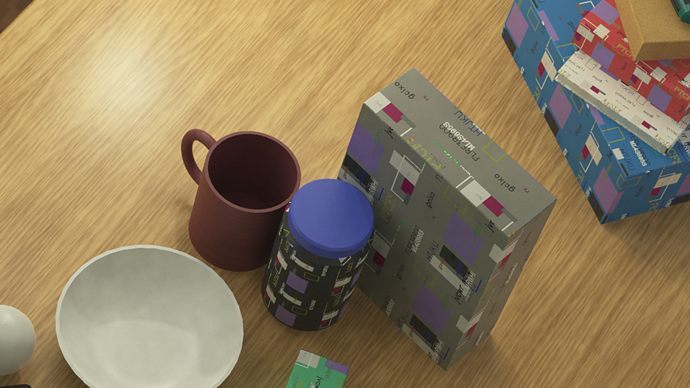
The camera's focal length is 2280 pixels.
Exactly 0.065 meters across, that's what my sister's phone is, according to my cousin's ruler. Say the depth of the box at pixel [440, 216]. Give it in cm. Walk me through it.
Actual span ≈ 18.6 cm
Edges: (348, 145), (510, 293)
Span in the image = sqrt((510 - 348)^2 + (293 - 145)^2) = 219 px
Depth = focal length * actual span / span in the image = 2280 * 18.6 / 219 = 193.6 cm
